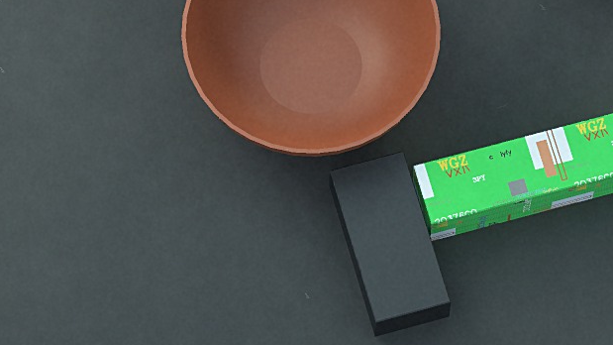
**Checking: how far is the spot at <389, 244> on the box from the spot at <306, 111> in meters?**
~0.13 metres

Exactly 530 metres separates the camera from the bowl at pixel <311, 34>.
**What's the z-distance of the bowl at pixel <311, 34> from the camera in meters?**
About 2.53 metres, going by the photo. Is 530 metres a typo?

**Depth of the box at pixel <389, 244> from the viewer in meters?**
~2.44 metres

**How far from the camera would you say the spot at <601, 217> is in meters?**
~2.49 metres

